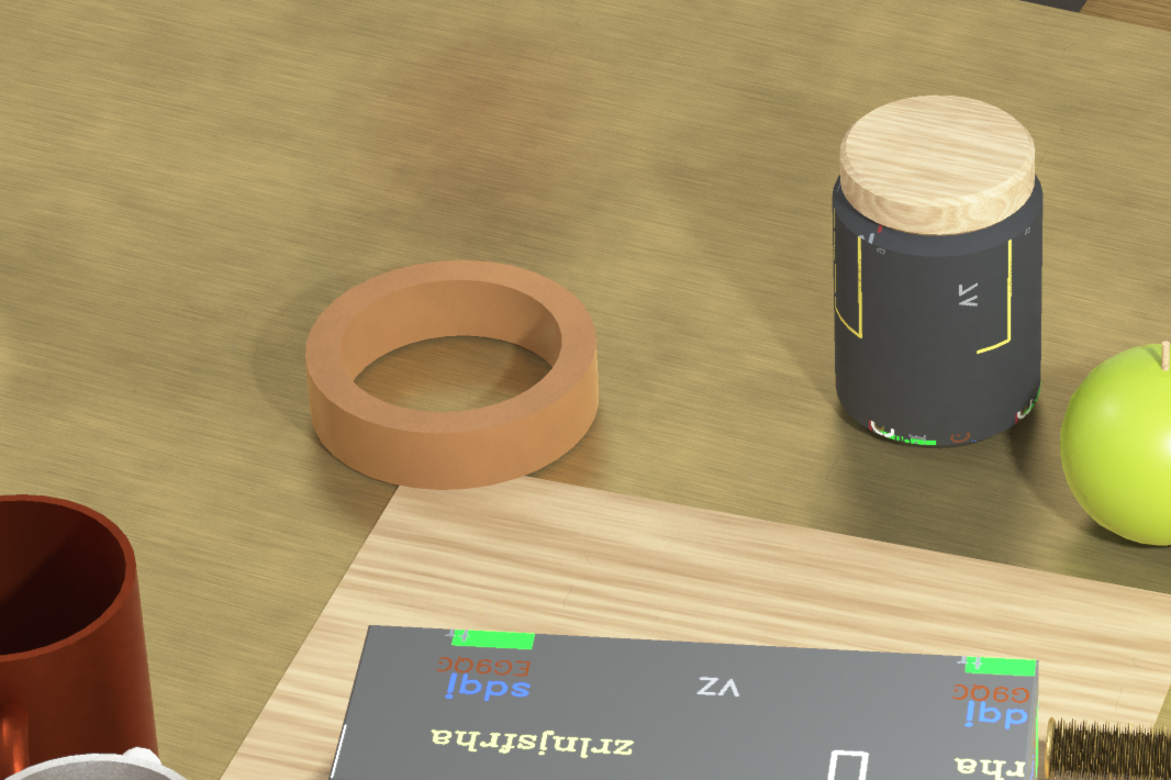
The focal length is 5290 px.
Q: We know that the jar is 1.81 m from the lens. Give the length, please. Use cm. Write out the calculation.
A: Depth ≈ 181.0 cm (your figure)
Edges: (938, 96), (938, 447)
Apparent span = 447 - 96 = 351 px
True span = depth × apparent span / focal length = 181.0 × 351 / 5290 = 12.0 cm
